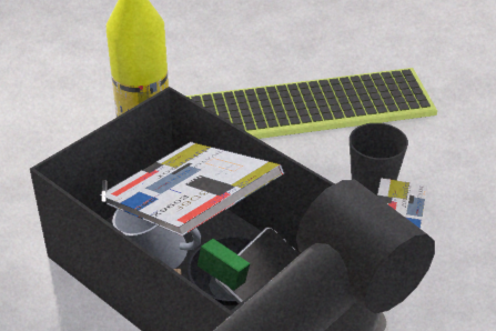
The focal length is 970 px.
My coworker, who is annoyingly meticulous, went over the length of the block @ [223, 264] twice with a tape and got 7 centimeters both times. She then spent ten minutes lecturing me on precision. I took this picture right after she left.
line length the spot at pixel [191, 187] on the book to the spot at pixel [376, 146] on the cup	38 centimeters
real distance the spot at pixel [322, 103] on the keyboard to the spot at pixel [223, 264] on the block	54 centimeters
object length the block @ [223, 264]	7 centimeters
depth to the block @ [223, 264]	123 centimeters
